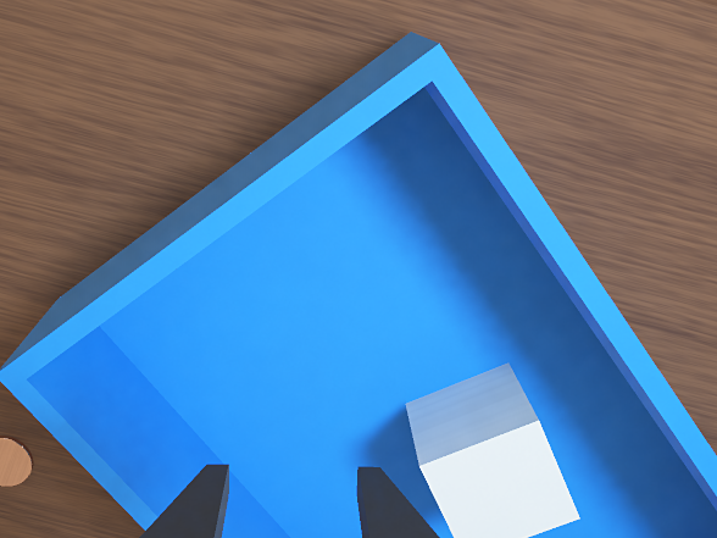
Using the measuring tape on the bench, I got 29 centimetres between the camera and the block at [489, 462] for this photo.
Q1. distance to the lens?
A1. 29 centimetres.

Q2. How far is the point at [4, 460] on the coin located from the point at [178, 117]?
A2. 17.1 centimetres.

